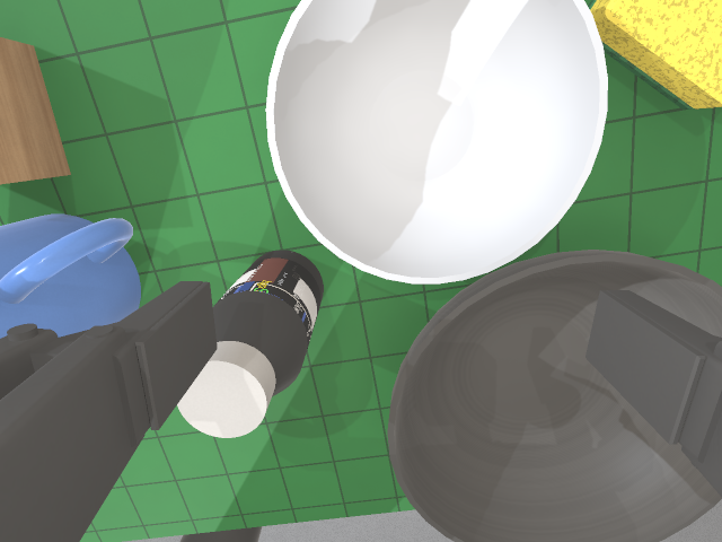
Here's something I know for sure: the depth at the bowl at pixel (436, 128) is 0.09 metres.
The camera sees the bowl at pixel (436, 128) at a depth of 0.09 metres.
